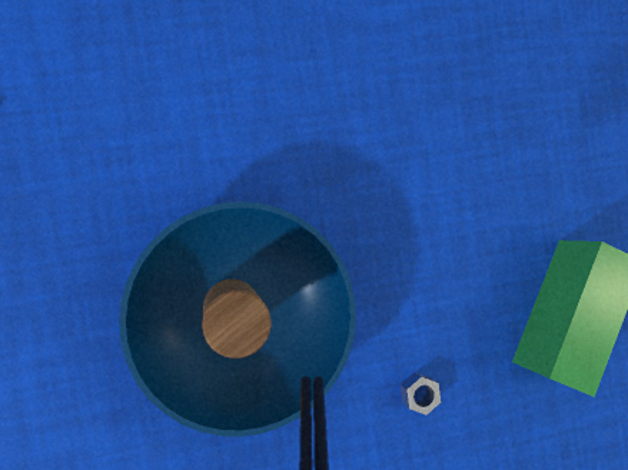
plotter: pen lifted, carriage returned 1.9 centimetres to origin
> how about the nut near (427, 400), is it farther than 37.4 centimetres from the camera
No.
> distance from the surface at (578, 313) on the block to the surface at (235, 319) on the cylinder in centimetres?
18.9 centimetres.
